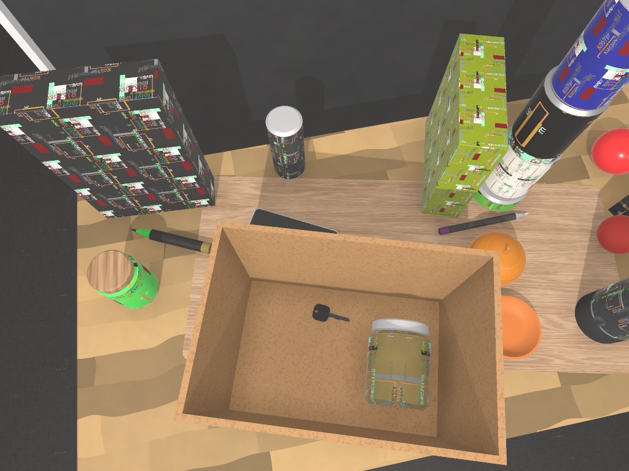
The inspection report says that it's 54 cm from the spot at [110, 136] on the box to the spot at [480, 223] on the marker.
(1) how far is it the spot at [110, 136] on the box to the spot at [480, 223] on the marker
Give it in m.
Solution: Using the given value, 0.54 meters.
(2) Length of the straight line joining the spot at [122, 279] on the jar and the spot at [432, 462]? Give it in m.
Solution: I get 1.183 meters.
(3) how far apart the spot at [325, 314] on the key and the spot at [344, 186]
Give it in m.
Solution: It comes to 0.217 meters.
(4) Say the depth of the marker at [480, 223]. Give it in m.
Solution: Depth: 0.684 meters.
